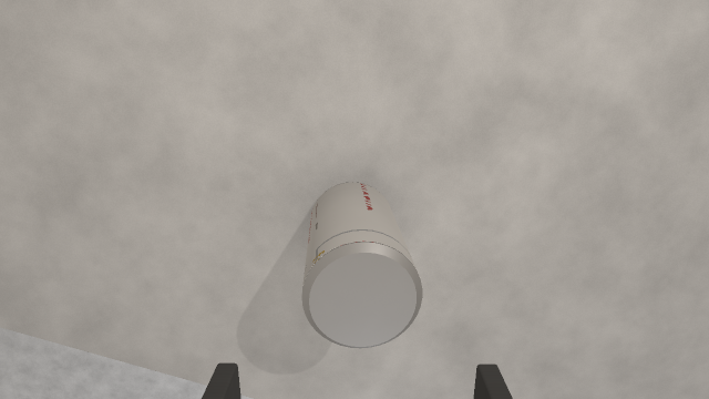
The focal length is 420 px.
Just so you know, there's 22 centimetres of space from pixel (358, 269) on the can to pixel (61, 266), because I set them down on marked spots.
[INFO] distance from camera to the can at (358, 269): 18 centimetres
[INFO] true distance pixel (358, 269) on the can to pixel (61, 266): 22 centimetres
